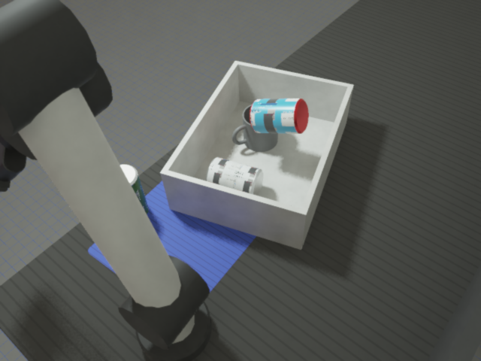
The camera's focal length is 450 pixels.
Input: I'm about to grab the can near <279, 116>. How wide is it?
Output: 0.072 m.
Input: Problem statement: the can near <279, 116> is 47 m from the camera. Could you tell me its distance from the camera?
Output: I think there's been a mix-up: it looks like 0.928 m, not 47 m.
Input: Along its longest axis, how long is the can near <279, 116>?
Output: 0.125 m.
